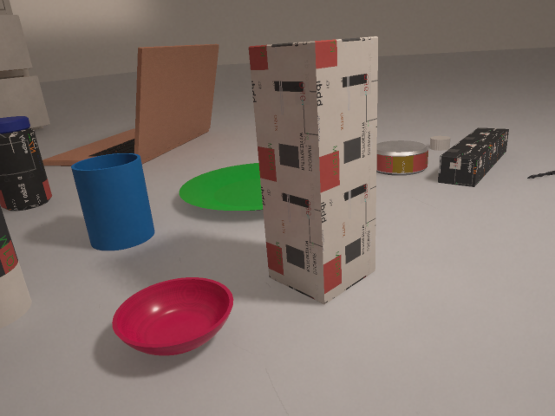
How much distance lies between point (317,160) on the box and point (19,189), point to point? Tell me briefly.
Around 48.1cm.
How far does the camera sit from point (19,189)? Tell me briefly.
Roughly 58.1cm.
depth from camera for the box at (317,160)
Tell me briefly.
28.8cm, roughly.
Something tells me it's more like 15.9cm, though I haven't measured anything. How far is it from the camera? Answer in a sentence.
It's roughly 28.8cm from the lens.
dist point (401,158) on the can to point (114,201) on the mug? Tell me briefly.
Roughly 39.4cm.
